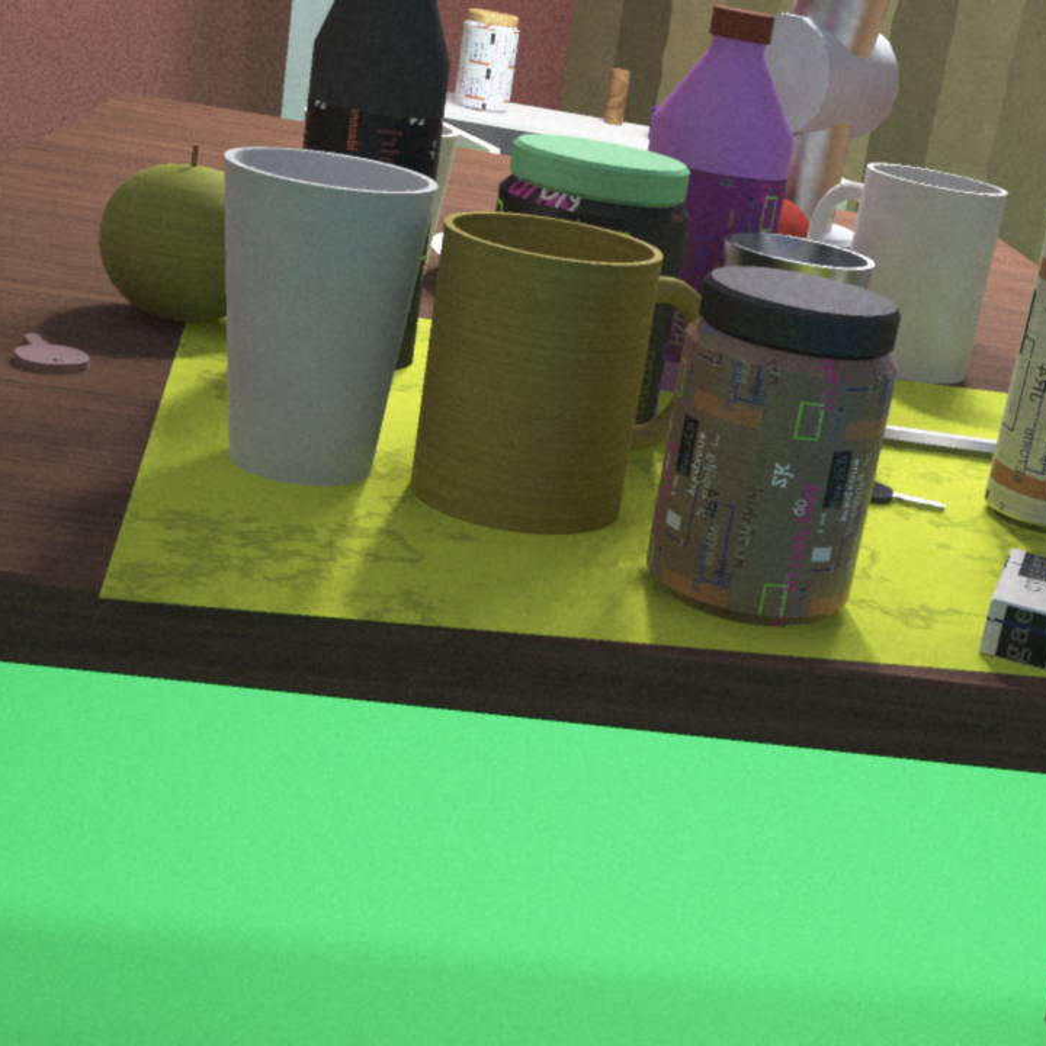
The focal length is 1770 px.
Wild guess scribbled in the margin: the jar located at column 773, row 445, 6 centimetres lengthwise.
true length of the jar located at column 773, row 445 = 12 centimetres.
